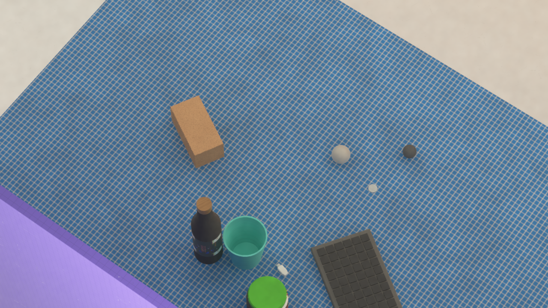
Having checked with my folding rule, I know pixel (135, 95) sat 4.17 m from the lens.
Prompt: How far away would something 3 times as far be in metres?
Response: 12.51

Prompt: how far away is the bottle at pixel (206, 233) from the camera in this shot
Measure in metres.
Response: 3.8

